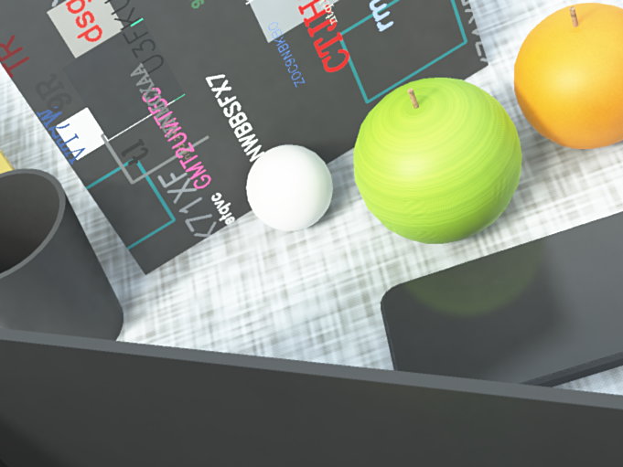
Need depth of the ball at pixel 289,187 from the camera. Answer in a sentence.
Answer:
The ball at pixel 289,187 sits about 62.1 cm away.
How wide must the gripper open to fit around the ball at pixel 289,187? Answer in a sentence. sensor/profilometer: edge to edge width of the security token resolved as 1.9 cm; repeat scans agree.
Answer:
I'd estimate 4.2 cm.
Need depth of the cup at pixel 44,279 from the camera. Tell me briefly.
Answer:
About 58.8 cm.
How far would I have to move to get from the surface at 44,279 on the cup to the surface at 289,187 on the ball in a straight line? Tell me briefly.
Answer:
roughly 12.4 cm
